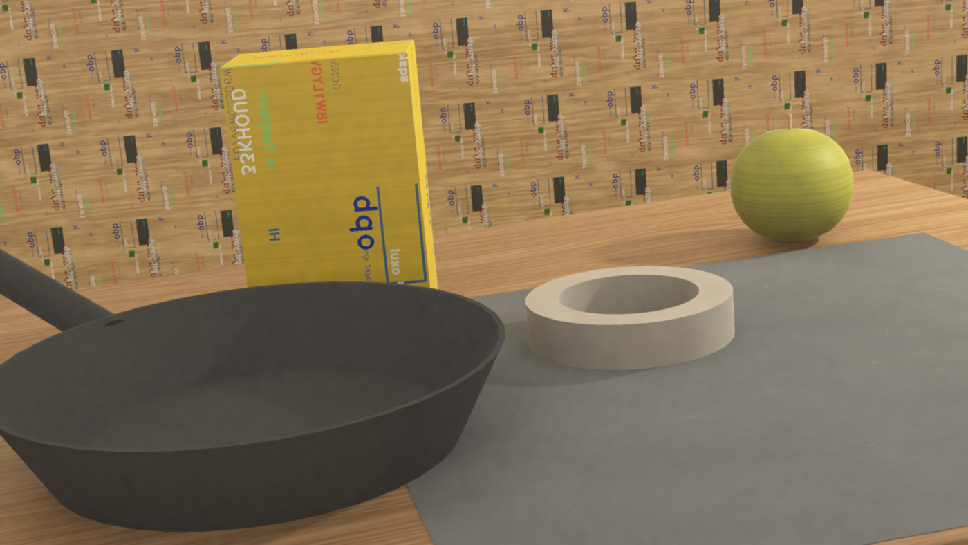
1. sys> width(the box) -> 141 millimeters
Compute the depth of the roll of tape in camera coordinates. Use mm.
~1022 millimeters
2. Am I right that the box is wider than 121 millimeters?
yes
